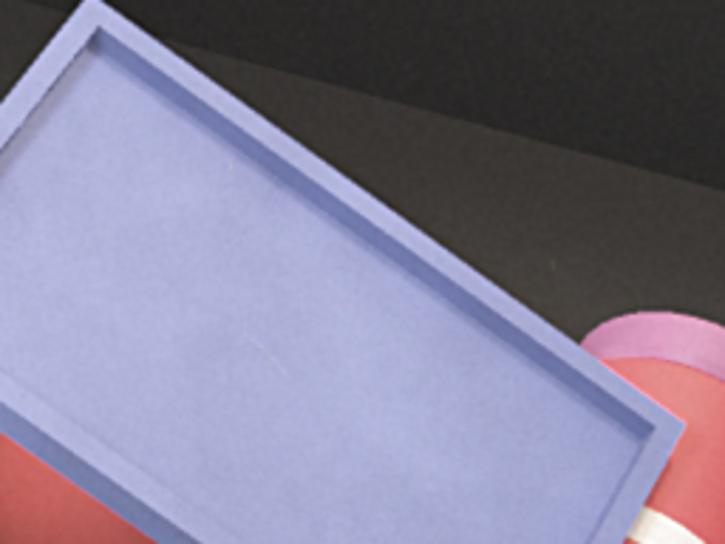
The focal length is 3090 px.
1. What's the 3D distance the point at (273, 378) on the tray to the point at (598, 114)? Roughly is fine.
Estimated: 8 inches.
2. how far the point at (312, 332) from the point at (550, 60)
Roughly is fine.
The distance is about 7 inches.
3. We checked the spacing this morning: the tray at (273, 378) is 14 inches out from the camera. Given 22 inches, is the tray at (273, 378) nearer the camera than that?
Yes.
